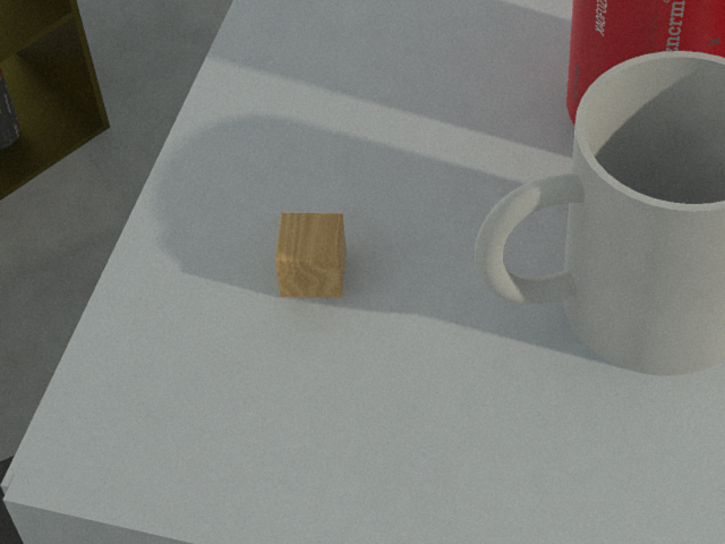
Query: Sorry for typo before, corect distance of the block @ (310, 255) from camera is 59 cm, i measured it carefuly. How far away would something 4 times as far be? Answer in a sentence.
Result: It works out to 236 cm.
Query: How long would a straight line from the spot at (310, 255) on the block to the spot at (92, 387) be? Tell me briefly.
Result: 10 cm
